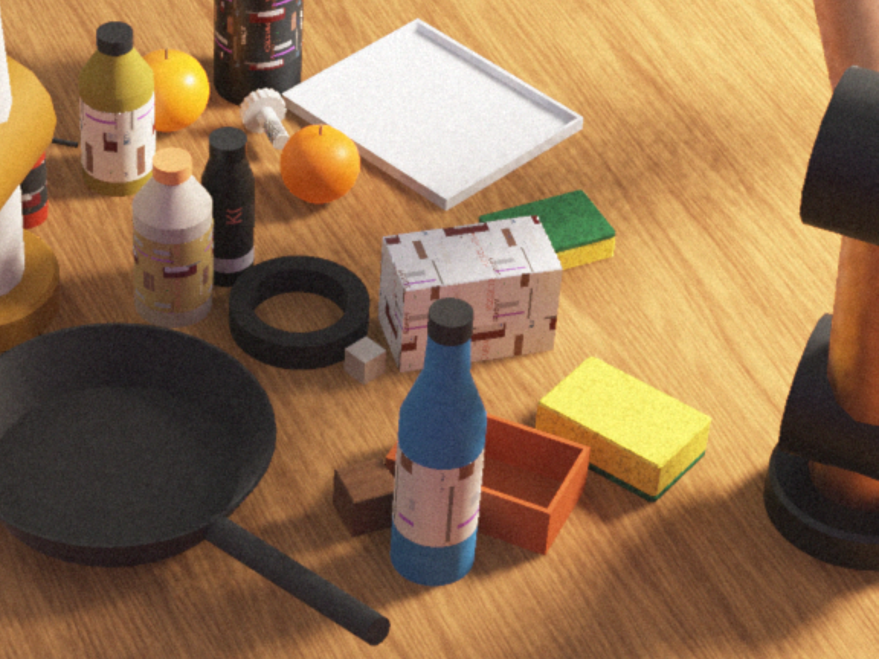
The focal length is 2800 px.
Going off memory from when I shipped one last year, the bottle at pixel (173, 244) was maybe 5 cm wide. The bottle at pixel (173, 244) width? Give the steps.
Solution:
Depth ≈ 214.5 cm
Edge pixels: (133, 237), (211, 237)
Span in pixels = 211 − 133 = 78 px
Real span = depth × span in pixels ÷ focal length = 214.5 × 78 ÷ 2800 = 6.0 cm
